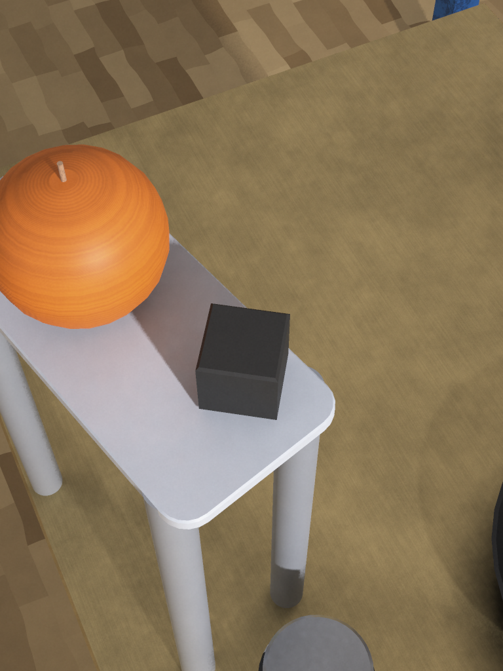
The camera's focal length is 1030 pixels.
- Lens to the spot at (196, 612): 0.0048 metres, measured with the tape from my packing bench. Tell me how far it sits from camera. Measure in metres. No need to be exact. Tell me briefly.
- About 0.55 metres, going by the photo. Is 0.0048 metres a typo?
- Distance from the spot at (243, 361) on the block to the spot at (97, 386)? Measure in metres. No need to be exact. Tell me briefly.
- I get 0.08 metres.
